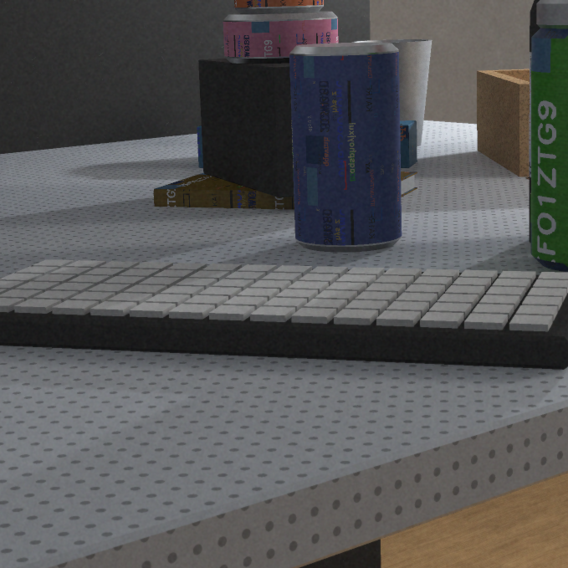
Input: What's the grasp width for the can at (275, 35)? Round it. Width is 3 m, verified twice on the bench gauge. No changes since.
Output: That 3 m doesn't fit this picture. I'd estimate 3cm.
